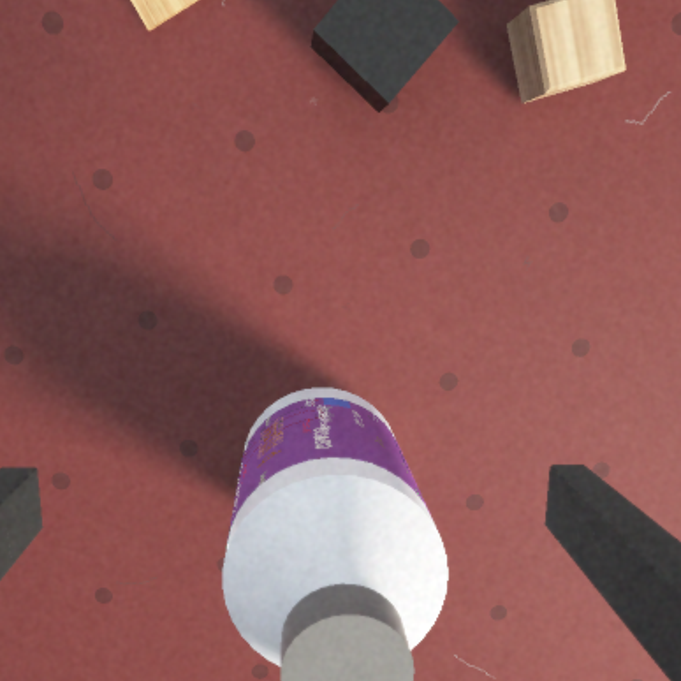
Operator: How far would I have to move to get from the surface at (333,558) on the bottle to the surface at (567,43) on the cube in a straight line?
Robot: Approximately 0.178 m.
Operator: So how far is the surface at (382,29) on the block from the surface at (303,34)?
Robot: The distance is about 0.036 m.
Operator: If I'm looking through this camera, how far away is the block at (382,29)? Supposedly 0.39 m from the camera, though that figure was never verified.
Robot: Roughly 0.231 m.
